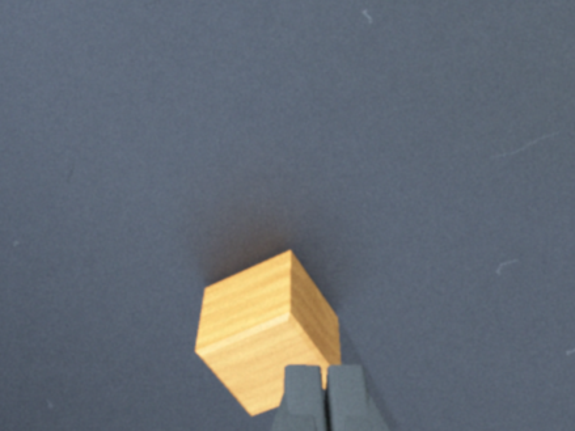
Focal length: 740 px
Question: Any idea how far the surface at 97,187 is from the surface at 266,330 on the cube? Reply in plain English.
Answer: Straight line: 2.8 inches.

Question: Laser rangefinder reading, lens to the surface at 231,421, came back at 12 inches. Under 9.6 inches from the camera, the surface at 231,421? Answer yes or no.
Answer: No

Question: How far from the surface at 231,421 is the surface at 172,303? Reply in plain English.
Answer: It comes to 2.6 inches.

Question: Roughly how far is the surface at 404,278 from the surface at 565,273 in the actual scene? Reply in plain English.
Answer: 2.2 inches

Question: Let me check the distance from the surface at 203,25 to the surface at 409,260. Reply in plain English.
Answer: 4.2 inches

